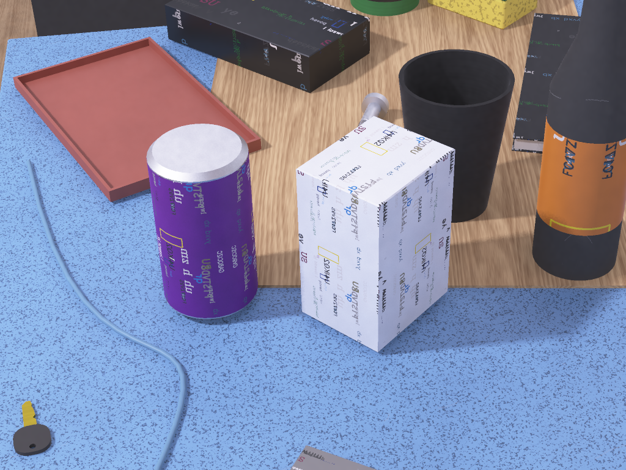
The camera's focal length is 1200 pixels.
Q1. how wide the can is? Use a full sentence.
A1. The physical width of the can comes out to 6.4 centimeters.

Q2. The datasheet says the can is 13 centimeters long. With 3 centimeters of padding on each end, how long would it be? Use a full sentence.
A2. That would be 19 centimeters.

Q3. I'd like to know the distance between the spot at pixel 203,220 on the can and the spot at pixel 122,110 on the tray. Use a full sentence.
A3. The Euclidean distance from the spot at pixel 203,220 on the can to the spot at pixel 122,110 on the tray measures 29.9 centimeters.

